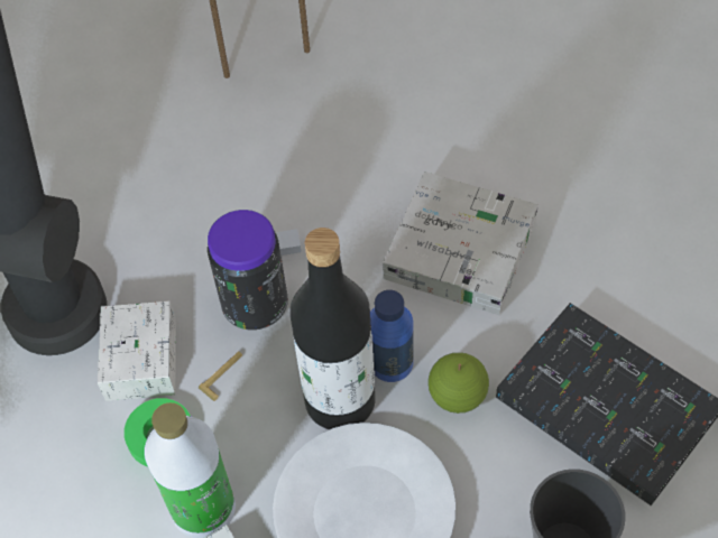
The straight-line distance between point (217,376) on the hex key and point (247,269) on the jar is 0.14m.
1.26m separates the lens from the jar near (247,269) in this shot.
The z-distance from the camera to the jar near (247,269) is 1.26m.
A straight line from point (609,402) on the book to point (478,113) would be 0.43m long.
